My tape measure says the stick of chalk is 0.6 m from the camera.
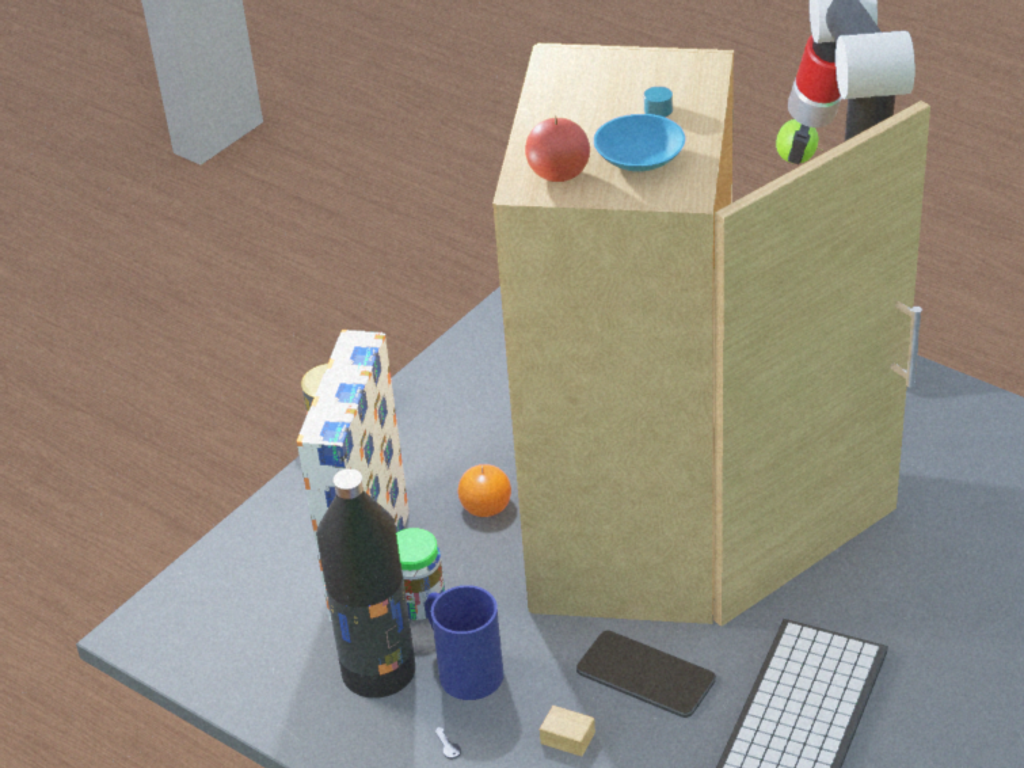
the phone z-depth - 2.41 m
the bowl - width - 0.09 m
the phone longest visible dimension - 0.15 m
